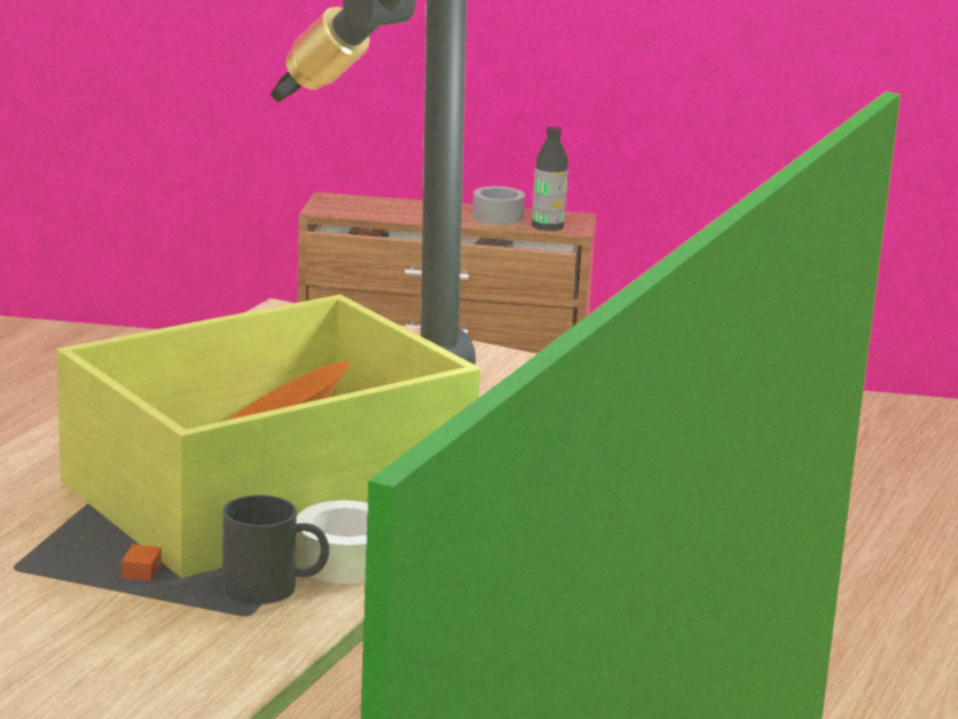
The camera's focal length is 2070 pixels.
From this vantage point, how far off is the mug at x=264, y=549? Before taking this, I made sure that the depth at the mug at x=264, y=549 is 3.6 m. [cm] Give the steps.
Distance from the camera ~ 360.0 cm (from the question)
There's nothing to calculate: the depth is 360.0 cm.
